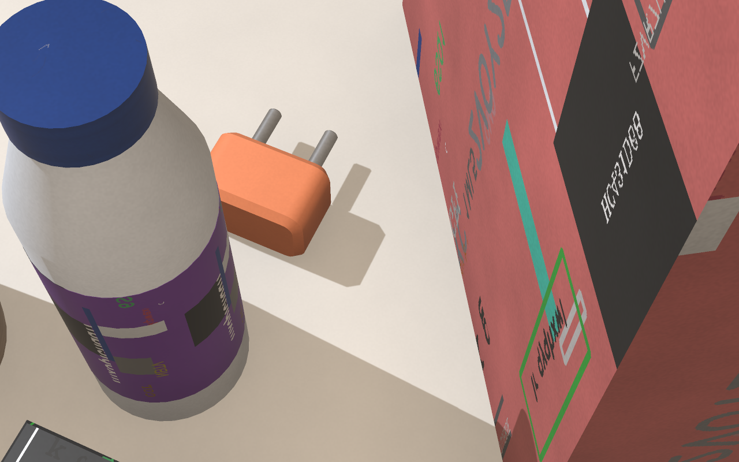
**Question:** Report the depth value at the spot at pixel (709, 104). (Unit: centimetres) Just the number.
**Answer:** 13.3

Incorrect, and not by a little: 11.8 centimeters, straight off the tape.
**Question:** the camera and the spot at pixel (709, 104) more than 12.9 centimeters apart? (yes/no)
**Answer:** no

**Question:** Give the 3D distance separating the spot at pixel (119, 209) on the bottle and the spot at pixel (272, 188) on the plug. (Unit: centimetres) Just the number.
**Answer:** 9.1

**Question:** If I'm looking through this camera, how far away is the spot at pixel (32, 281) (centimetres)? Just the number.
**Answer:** 29.4

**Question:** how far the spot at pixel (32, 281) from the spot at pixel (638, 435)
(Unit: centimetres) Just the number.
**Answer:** 16.8

